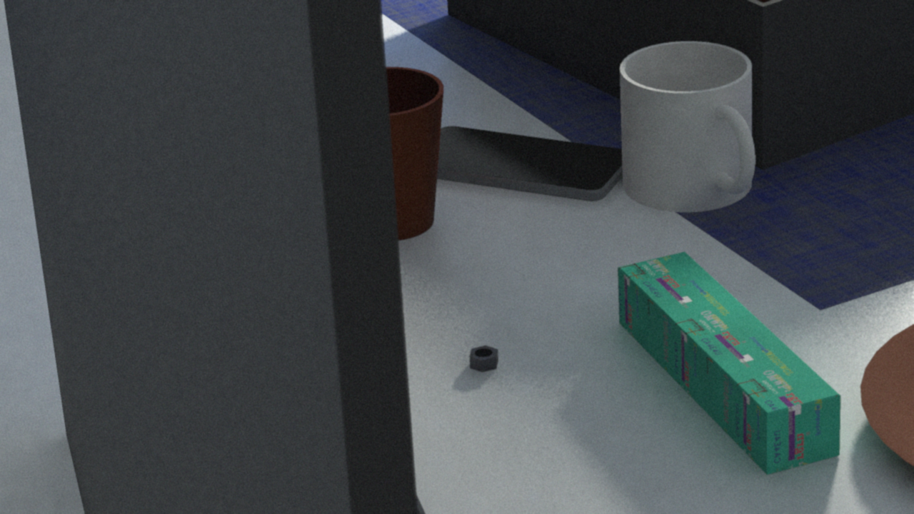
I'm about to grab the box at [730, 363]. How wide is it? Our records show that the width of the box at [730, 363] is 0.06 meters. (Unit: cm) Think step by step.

Real span ≈ 6.0 cm (from the question)
Answer: 6.0 cm
